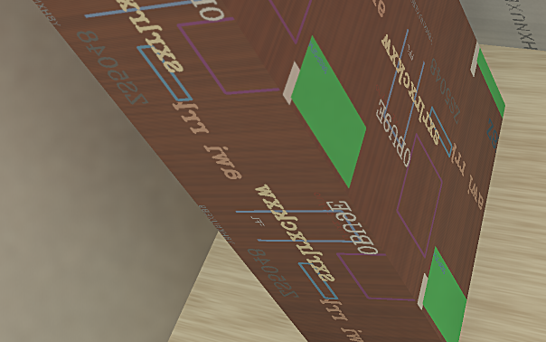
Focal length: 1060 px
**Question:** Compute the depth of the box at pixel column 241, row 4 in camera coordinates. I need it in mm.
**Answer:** 189

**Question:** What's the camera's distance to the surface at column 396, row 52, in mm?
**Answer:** 249

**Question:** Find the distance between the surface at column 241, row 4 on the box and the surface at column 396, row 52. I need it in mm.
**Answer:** 69

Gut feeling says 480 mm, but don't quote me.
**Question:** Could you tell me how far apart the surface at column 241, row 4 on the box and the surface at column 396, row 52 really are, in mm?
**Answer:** 69

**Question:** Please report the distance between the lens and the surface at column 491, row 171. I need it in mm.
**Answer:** 304

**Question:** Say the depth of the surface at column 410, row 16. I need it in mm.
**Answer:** 257

